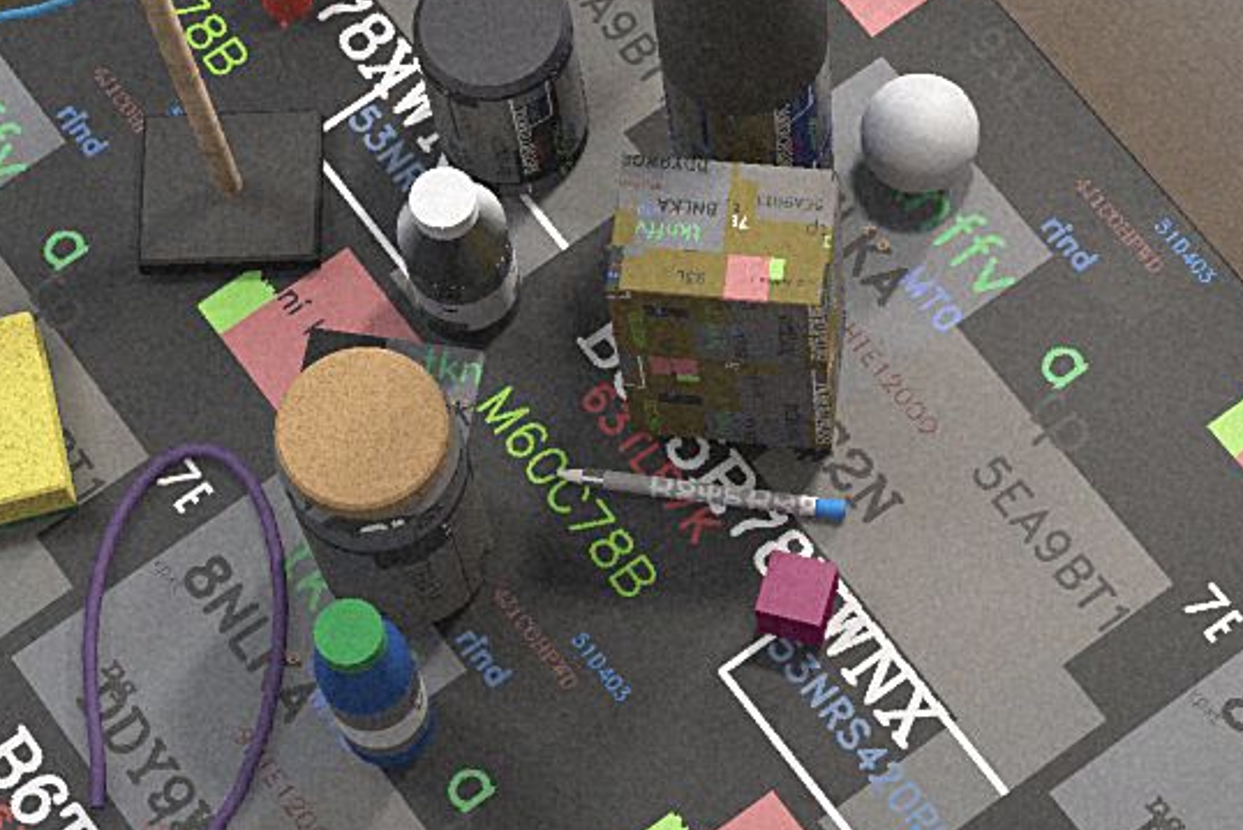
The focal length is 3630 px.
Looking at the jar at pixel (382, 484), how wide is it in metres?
0.08 m.
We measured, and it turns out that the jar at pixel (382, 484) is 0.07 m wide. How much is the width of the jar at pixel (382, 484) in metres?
0.07 m.
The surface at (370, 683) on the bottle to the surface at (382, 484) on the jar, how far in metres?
0.08 m.
